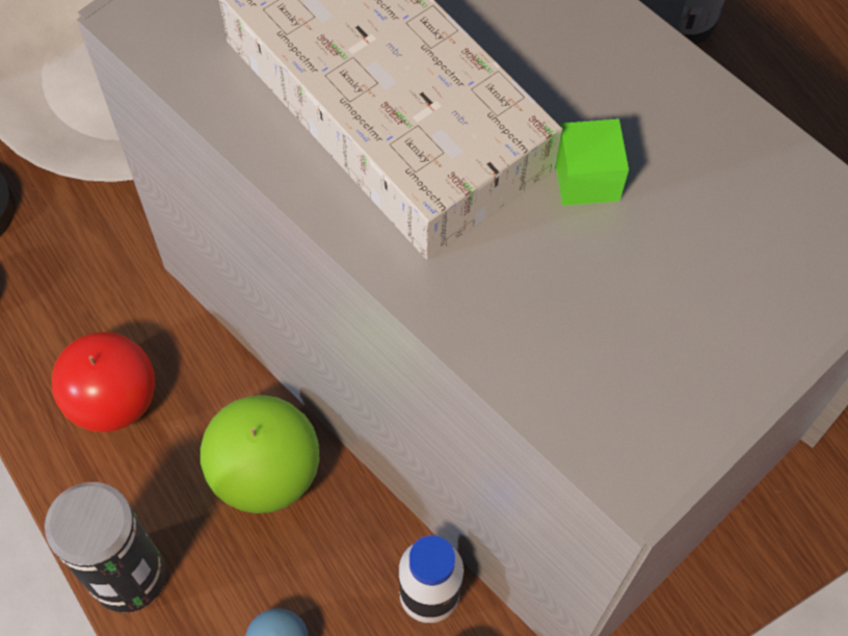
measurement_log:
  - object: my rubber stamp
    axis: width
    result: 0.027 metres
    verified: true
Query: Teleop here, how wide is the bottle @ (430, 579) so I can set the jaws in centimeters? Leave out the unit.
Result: 4.1
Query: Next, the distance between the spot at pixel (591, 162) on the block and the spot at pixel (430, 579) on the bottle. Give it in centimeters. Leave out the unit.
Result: 29.8
